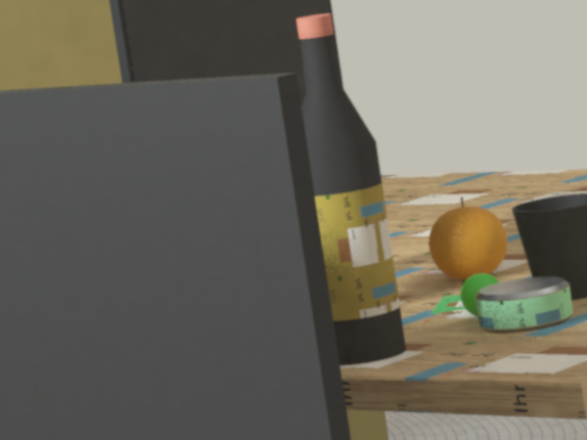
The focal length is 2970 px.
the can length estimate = 0.08 m
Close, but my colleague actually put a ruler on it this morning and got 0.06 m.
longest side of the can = 0.06 m
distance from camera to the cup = 1.96 m
